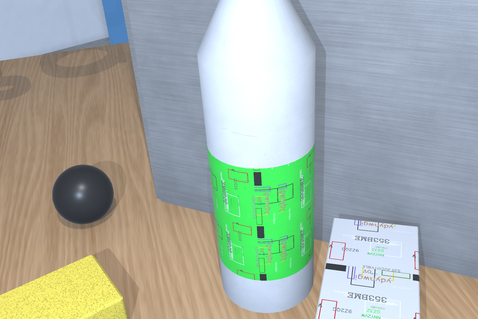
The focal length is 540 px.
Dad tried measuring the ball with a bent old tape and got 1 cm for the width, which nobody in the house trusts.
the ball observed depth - 58 cm
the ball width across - 6 cm
